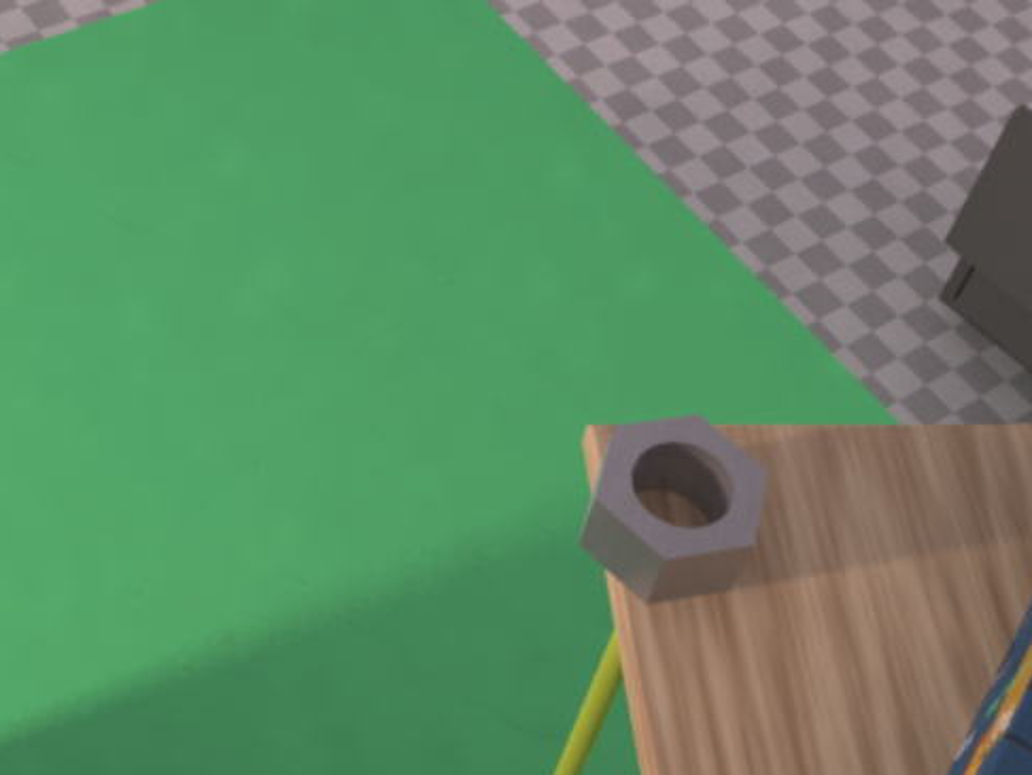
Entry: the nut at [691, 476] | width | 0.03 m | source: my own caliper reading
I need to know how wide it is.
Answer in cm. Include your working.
Actual size ≈ 3.0 cm (given)
There's nothing to calculate: the width is 3.0 cm.
